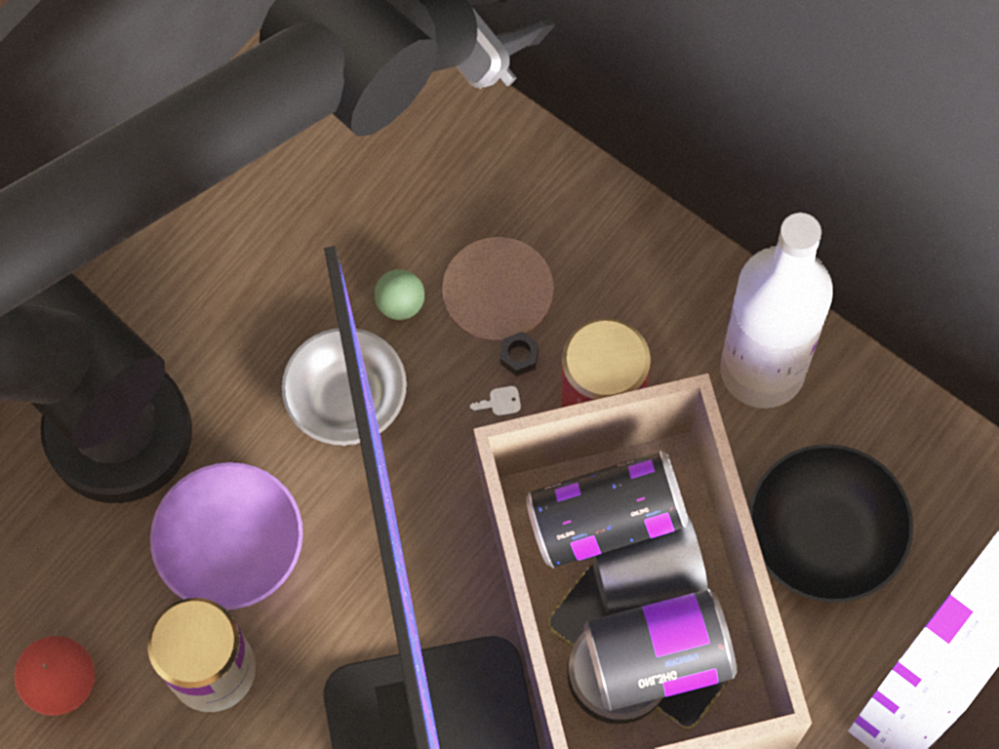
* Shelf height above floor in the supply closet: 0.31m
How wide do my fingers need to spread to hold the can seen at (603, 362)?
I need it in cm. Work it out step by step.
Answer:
Depth ≈ 177.4 cm
Edge pixels: (562, 367), (647, 347)
Apparent size = √((647 − 562)² + (367 − 347)²) = 87 px
Focal length ≈ 2120 px
Physical size = depth × apparent size ÷ focal length = 177.4 × 87 ÷ 2120 = 7.3 cm
